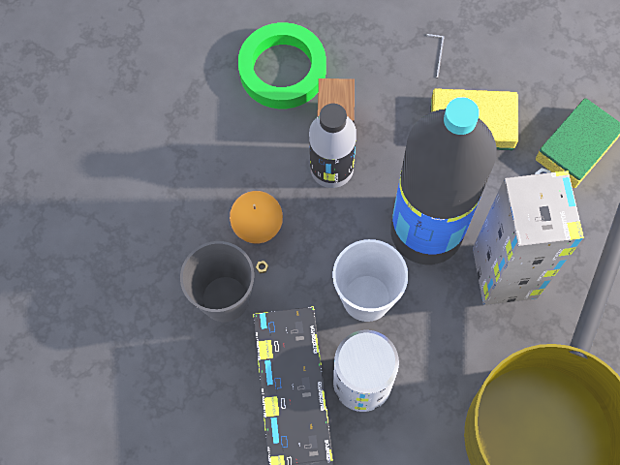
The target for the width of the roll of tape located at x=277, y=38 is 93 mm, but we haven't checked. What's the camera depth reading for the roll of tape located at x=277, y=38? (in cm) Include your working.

Physical span ≈ 11.0 cm
Endpoints: (238, 65), (325, 65)
Span in pixels = 325 − 238 = 87 px
Focal length ≈ 950 px
Depth = focal length × physical span ÷ span in pixels = 950 × 11.0 ÷ 87 = 120.1 cm
